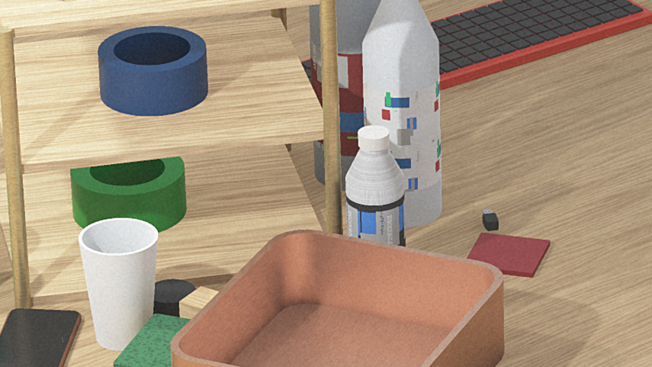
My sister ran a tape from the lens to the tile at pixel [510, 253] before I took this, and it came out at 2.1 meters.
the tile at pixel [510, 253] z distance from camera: 2.1 meters
